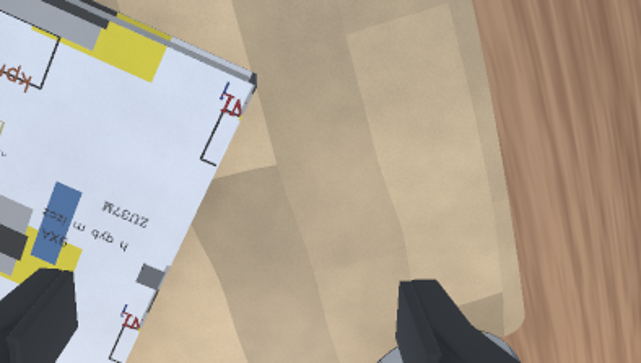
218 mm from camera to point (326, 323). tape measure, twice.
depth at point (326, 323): 218 mm
